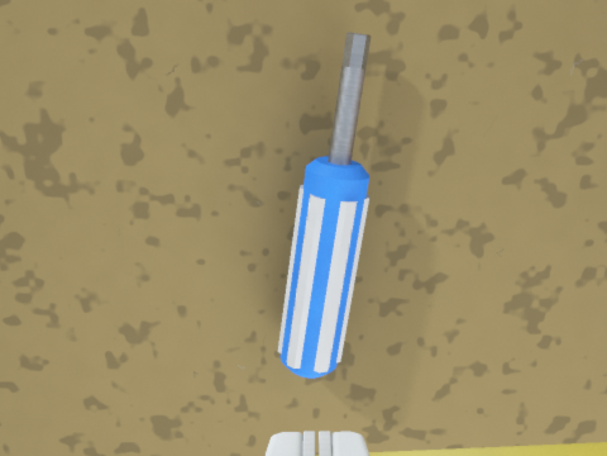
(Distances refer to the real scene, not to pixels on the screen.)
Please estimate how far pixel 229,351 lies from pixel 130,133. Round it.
Approximately 9cm.
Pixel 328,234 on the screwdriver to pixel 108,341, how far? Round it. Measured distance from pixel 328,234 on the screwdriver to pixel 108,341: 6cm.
6cm.
